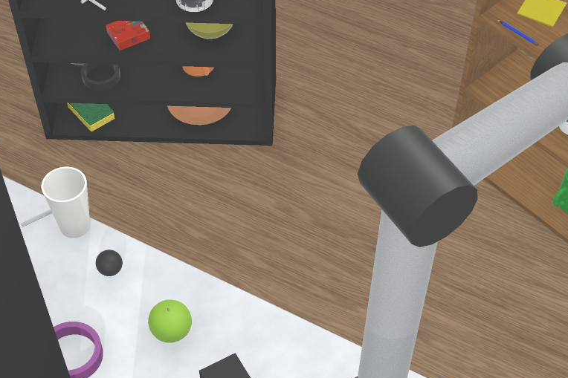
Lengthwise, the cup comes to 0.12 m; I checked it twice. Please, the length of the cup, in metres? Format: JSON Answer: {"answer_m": 0.12}
